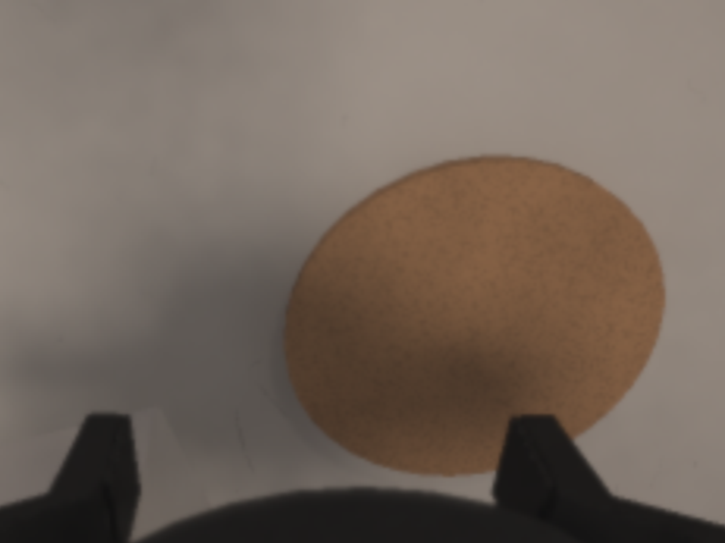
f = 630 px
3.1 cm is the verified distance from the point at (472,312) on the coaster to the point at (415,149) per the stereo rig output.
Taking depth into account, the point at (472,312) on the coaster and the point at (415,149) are 3.1 cm apart.
